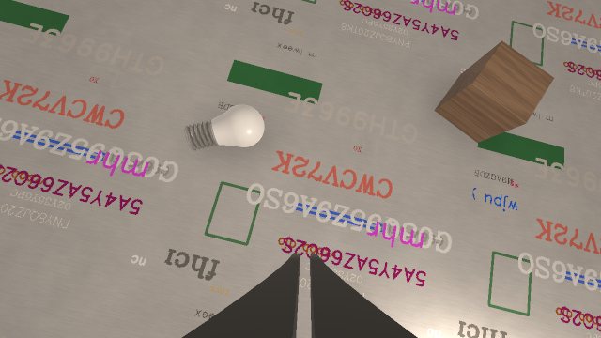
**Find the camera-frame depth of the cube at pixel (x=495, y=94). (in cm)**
24.1

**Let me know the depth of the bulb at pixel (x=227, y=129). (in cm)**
24.1

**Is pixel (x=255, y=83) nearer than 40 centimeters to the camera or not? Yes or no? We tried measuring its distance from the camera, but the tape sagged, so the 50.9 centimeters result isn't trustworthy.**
Yes

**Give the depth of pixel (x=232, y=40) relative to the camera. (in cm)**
30

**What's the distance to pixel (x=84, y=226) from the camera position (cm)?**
24.9

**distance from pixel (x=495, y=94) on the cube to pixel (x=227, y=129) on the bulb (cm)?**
25.4

